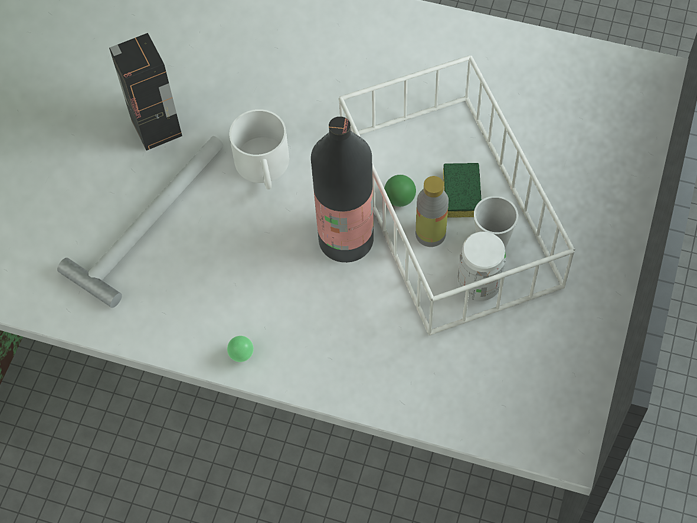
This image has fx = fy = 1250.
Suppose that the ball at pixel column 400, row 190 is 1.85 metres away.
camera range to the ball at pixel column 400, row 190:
1.85 metres
